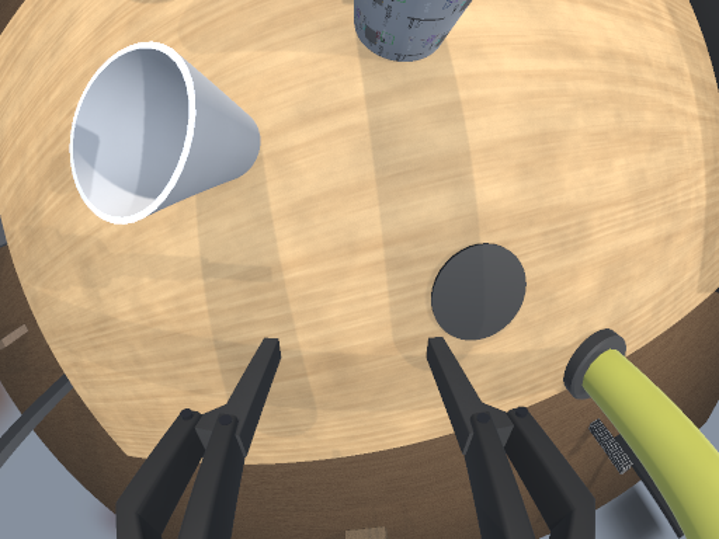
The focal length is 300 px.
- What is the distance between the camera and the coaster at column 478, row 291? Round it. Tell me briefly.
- Maybe 23 cm.
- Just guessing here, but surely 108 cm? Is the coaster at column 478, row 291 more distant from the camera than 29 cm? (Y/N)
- N
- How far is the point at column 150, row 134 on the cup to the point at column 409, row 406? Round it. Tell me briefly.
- I'd say 31 cm.
